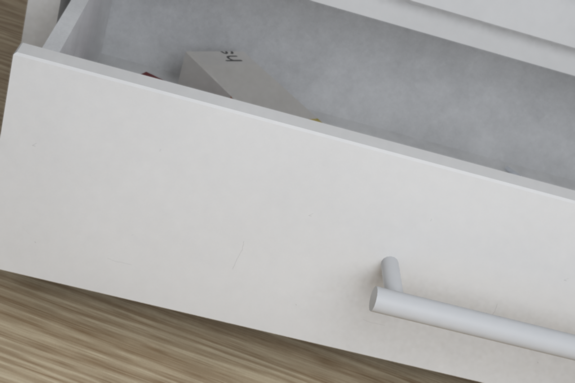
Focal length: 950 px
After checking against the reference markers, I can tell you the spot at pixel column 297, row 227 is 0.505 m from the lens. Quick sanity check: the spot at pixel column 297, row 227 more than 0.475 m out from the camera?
yes
